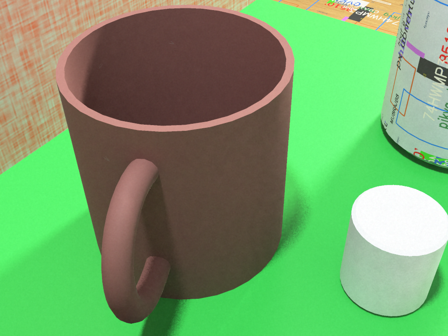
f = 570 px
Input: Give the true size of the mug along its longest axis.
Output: 12.1 centimetres
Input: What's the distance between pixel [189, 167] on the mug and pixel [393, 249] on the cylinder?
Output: 7.8 centimetres
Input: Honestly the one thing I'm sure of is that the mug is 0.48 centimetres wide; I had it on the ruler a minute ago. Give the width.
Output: About 8 centimetres, going by the photo. Is 0.48 centimetres a typo?
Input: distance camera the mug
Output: 18.5 centimetres
